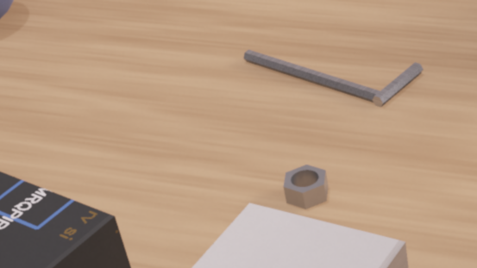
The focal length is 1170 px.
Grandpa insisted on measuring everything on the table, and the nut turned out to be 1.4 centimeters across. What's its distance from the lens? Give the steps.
Physical span ≈ 1.4 cm (your figure)
Endpoints: (284, 190), (327, 183)
Apparent span = √((327 − 284)² + (190 − 183)²) = 44 px
Depth = focal length × physical span ÷ apparent span = 1170 × 1.4 ÷ 44 = 37.2 cm
